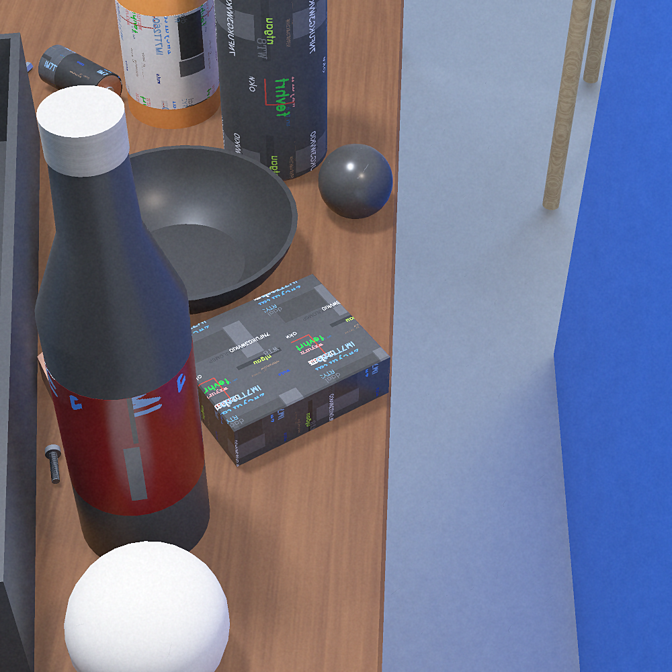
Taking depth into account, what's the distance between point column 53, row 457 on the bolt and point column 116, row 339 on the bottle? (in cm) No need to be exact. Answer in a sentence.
The segment joining point column 53, row 457 on the bolt and point column 116, row 339 on the bottle has a length of 16 centimeters.
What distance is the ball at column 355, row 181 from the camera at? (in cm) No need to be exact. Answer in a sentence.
The depth at the ball at column 355, row 181 is 74 centimeters.
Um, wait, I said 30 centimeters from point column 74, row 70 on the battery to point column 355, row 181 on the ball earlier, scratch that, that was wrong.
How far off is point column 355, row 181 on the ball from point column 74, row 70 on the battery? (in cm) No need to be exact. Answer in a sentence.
The segment joining point column 74, row 70 on the battery and point column 355, row 181 on the ball has a length of 21 centimeters.
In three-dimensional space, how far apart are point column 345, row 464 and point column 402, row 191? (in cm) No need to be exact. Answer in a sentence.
The 3D distance between point column 345, row 464 and point column 402, row 191 comes to 165 centimeters.
